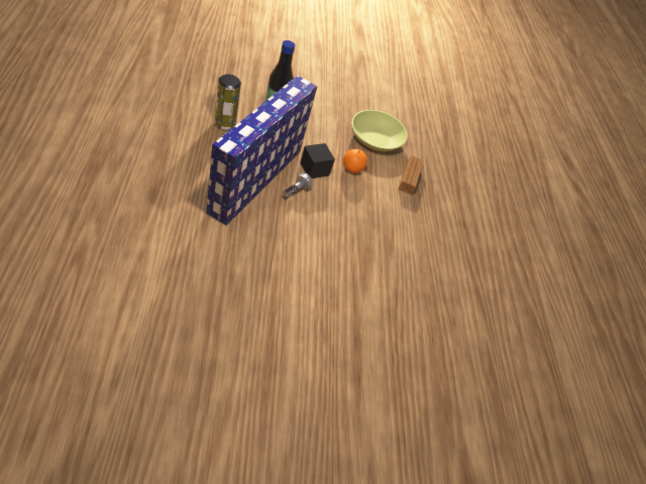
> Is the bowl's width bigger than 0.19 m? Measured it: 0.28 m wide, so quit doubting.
yes
